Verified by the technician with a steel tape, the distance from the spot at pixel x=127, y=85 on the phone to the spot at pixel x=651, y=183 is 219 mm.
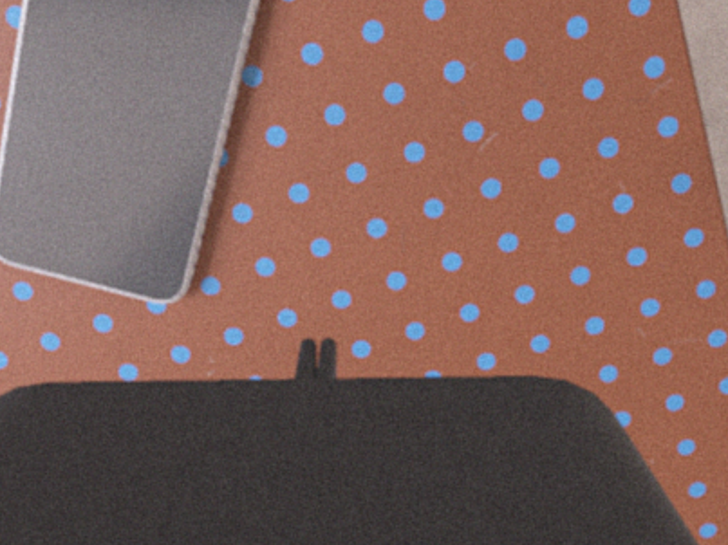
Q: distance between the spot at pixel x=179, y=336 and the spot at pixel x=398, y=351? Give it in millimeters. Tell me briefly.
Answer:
It comes to 98 mm.
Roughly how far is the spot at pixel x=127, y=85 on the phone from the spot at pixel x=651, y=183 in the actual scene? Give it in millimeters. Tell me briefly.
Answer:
It's 219 mm, as stated.
